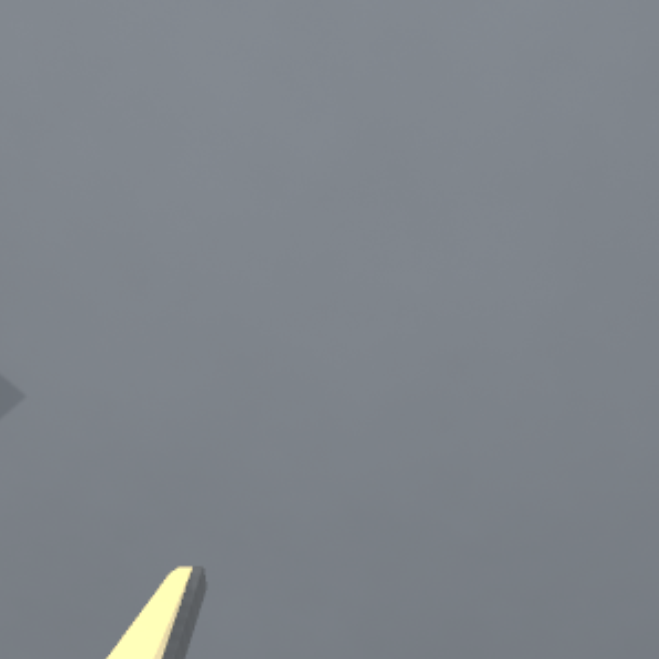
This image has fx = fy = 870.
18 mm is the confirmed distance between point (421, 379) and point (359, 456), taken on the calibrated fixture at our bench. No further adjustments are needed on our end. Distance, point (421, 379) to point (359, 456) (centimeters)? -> 1.8 cm.
